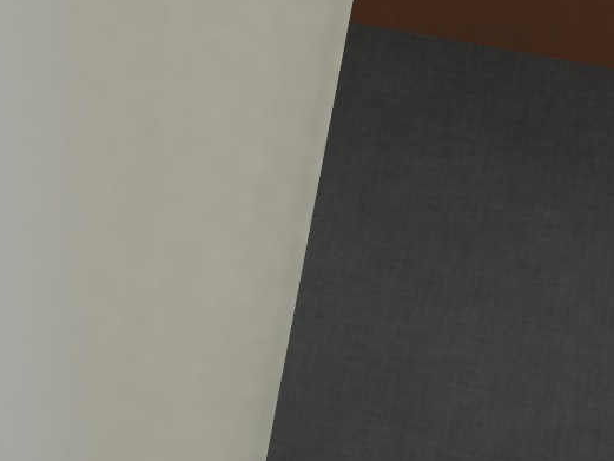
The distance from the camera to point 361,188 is 857 mm.
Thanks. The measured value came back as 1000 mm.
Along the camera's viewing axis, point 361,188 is 1000 mm out.
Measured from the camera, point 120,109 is 317 mm away.
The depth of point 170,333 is 379 mm.
